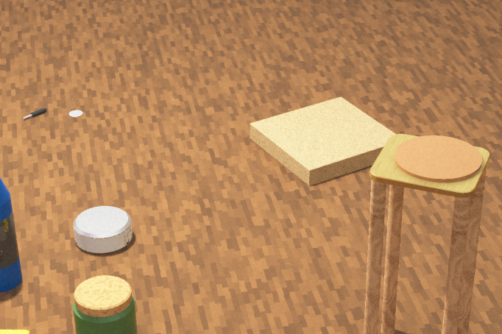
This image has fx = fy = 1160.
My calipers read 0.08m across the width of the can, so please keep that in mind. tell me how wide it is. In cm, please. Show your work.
Real span: about 8.0 cm (from the question)
So the width is 8.0 cm.
